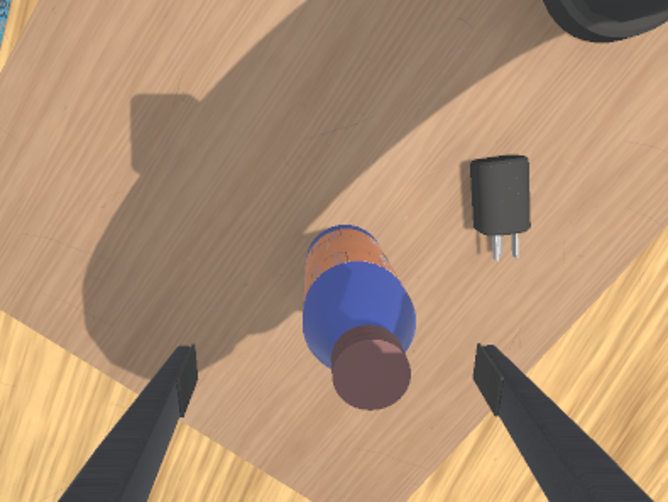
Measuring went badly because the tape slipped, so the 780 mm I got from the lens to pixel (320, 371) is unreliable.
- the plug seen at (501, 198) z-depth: 280 mm
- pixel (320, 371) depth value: 341 mm
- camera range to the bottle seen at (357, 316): 188 mm
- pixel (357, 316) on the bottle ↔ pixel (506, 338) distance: 197 mm
